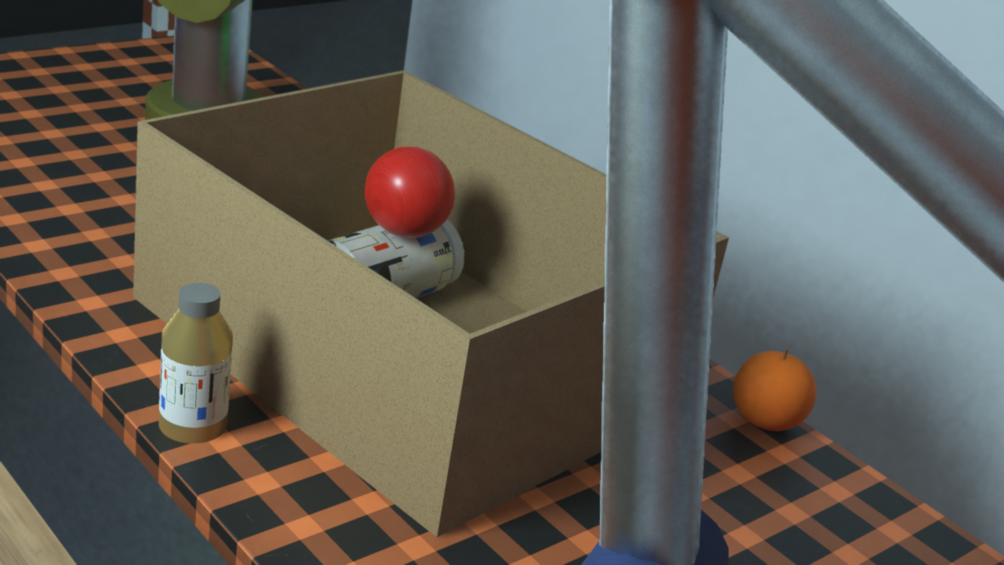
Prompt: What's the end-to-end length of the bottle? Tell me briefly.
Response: It's about 126 mm long.

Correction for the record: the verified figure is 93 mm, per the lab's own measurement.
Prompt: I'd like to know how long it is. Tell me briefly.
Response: I'll go with the given 93 mm.

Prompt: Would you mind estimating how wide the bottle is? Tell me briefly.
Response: 38 mm wide.

